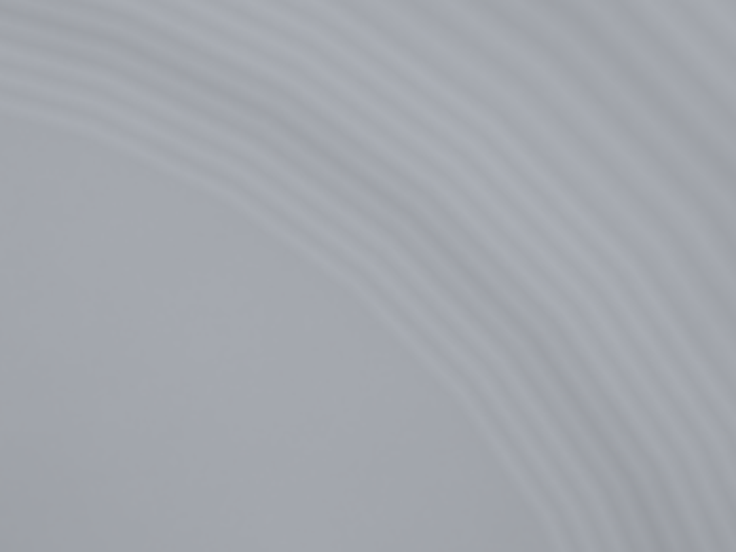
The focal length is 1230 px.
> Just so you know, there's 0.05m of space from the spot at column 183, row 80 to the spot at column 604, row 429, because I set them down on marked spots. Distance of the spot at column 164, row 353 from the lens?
0.116m
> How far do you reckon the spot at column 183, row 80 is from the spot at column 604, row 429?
0.05m
